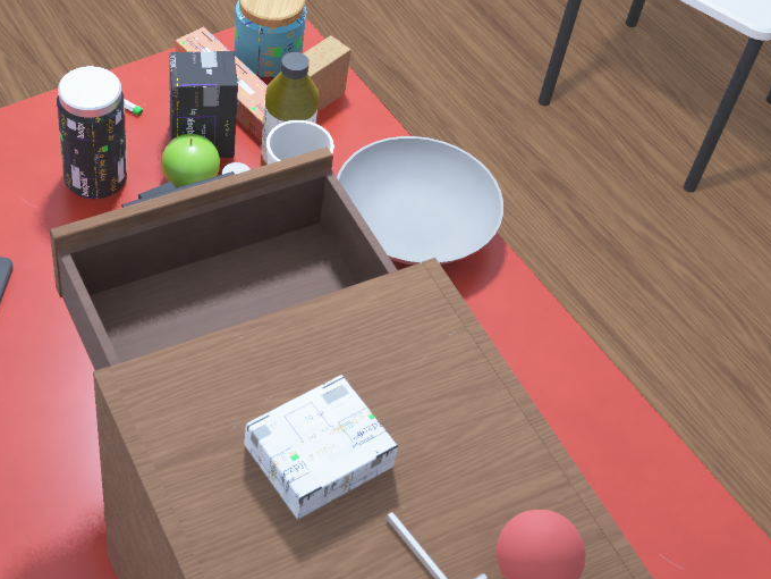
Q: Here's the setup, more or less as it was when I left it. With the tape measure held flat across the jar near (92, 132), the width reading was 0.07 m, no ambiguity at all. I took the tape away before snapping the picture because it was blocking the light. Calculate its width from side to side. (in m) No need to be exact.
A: 0.07
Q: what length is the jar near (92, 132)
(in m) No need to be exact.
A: 0.15
